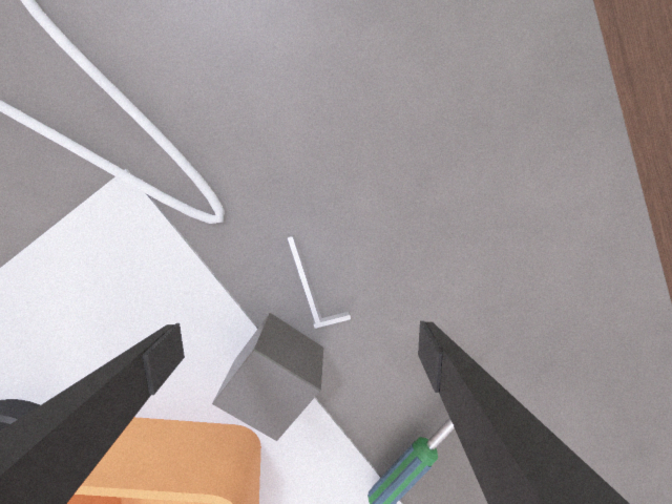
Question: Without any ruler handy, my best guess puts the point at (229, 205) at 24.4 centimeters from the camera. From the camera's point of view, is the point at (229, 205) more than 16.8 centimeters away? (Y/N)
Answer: Y

